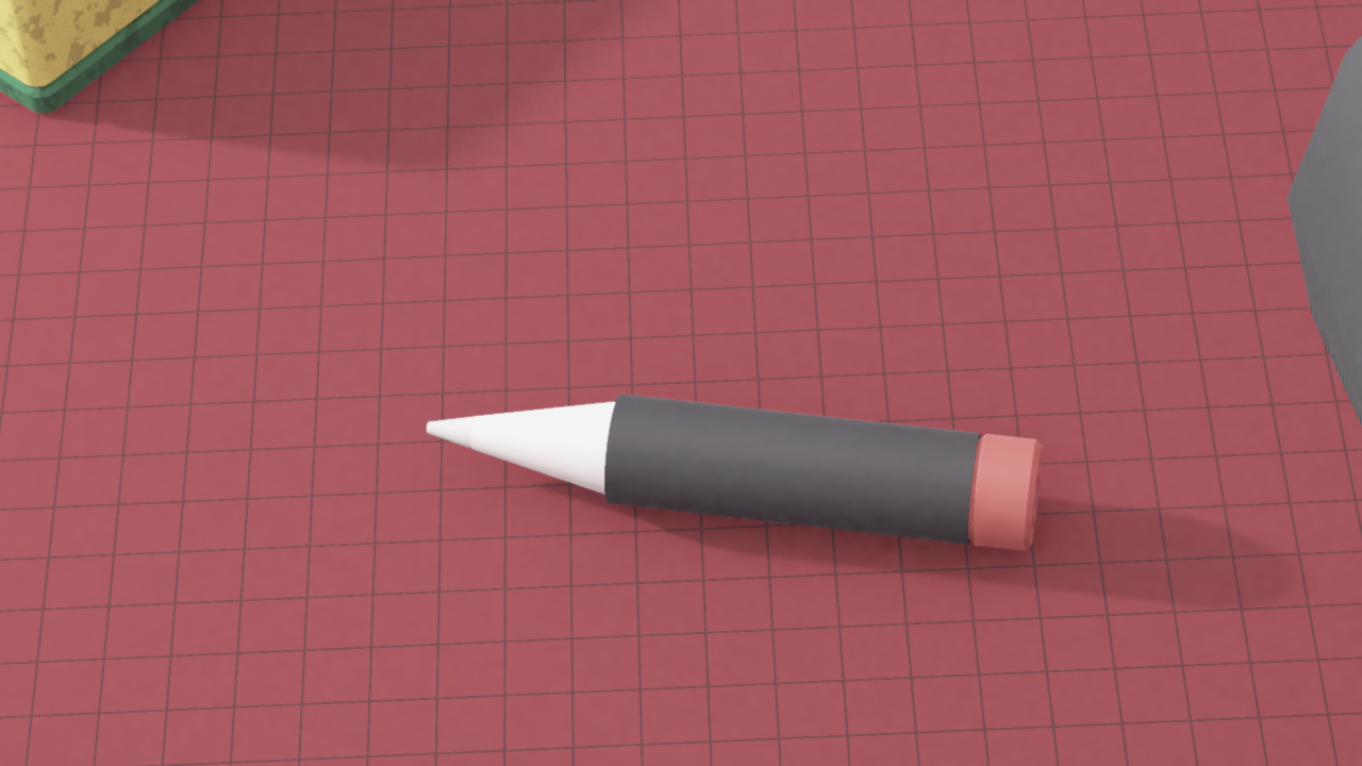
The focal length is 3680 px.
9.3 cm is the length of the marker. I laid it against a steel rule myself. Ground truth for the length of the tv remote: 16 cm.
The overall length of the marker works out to 9.3 cm.
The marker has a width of 1.6 cm.
